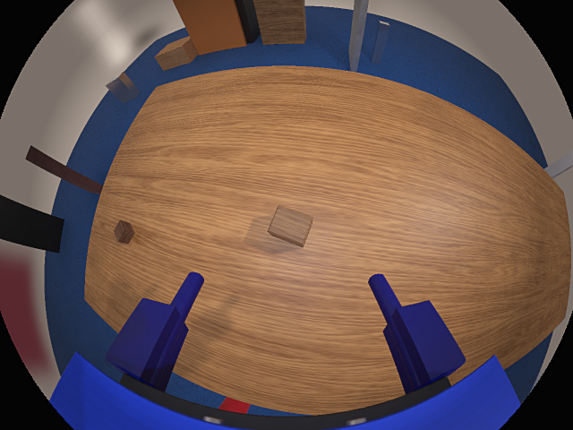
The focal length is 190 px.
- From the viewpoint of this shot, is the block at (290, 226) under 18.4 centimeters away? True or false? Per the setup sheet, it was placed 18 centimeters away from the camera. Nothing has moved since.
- true
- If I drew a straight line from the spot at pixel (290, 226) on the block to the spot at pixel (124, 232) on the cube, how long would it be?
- about 25.6 centimeters
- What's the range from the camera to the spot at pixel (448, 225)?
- about 19.1 centimeters
